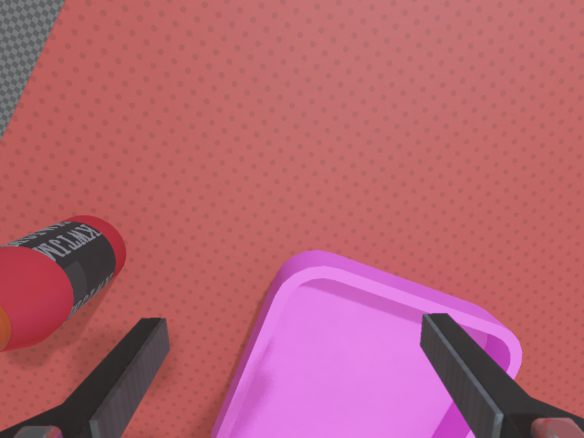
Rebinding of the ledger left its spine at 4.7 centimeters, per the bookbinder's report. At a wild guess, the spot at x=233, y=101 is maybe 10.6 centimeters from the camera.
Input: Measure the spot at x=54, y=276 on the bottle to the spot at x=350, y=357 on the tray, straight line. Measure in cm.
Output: 19.2
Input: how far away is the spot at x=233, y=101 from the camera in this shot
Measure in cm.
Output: 19.7
